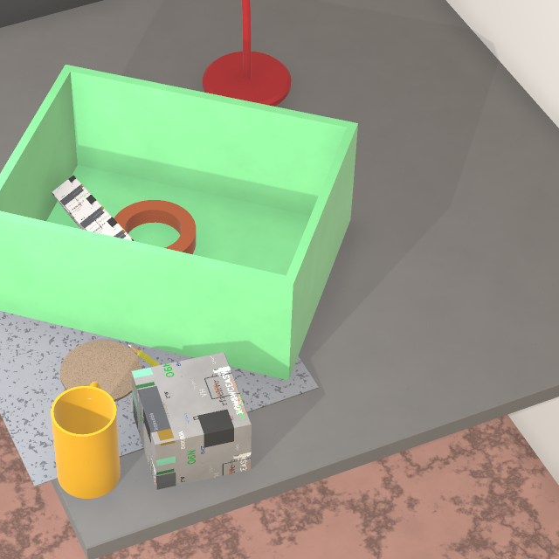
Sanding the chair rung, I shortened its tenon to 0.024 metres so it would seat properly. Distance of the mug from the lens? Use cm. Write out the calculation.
True size: about 7.1 cm
Edges: (54, 444), (117, 437)
Apparent size = sqrt((117 - 54)^2 + (444 - 437)^2) = 63 px
Focal length: about 1750 px
Depth = focal length * true size / apparent size = 1750 * 7.1 / 63 = 197.2 cm
